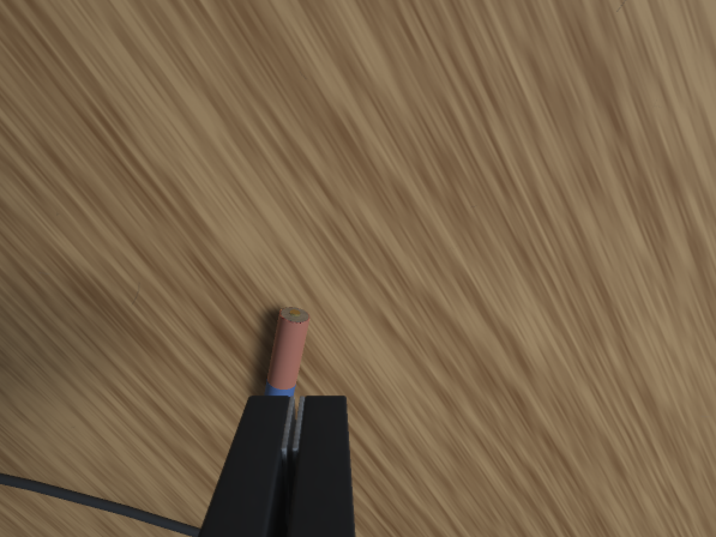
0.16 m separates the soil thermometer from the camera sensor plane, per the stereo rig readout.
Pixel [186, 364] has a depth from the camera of 0.24 m.
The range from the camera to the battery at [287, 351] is 0.219 m.
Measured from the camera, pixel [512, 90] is 0.188 m away.
